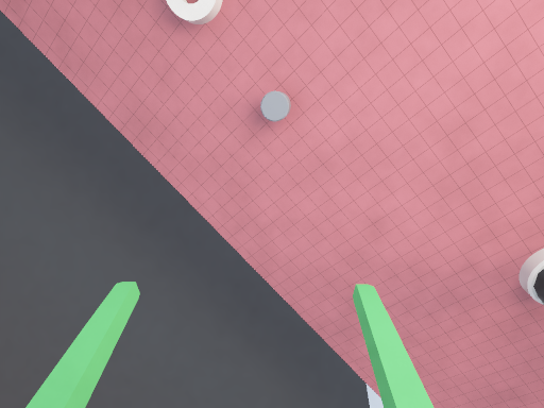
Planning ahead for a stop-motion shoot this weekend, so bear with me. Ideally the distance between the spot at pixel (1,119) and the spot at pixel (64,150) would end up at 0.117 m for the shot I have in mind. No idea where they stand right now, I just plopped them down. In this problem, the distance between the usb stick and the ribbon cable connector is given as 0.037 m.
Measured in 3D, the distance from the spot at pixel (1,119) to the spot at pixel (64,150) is 0.123 m.
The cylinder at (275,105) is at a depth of 0.329 m.
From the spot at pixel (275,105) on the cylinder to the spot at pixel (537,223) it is 0.367 m.
